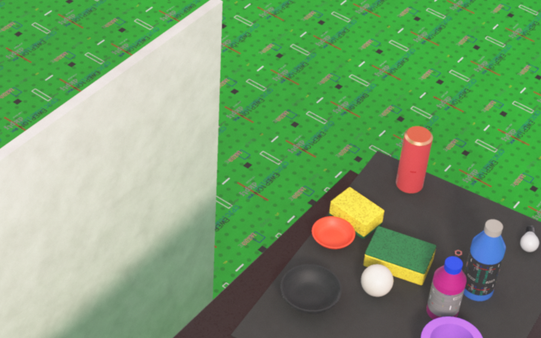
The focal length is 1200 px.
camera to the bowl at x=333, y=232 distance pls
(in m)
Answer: 2.22m
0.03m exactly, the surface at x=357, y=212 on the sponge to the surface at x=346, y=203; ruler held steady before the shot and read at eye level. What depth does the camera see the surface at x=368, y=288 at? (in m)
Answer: 2.23m
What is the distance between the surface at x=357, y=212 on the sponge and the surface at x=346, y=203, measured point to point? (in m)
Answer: 0.03m
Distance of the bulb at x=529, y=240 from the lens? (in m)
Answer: 2.34m
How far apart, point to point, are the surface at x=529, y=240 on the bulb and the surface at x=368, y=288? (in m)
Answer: 0.35m
